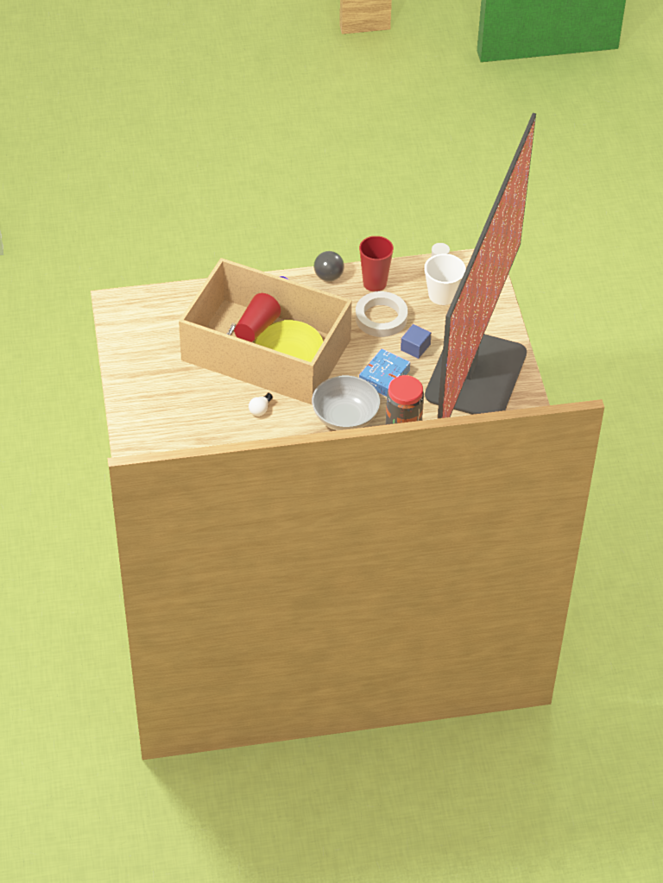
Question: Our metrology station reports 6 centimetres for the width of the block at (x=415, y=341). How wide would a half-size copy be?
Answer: 3 centimetres

